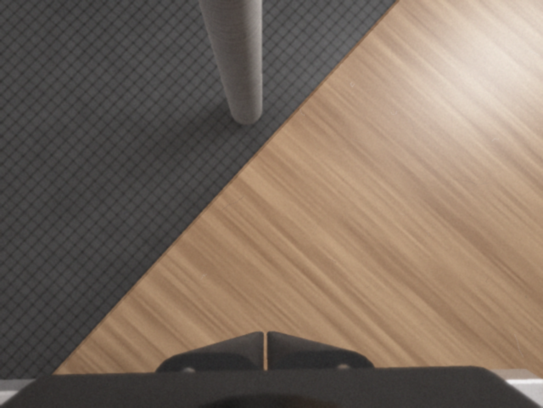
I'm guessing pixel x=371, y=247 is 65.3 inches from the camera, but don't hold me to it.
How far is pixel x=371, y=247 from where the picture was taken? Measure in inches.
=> Along the camera's viewing axis, pixel x=371, y=247 is 8.9 inches out.
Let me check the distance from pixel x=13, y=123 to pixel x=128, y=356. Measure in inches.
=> Measured point to point, pixel x=13, y=123 and pixel x=128, y=356 are 40.7 inches apart.
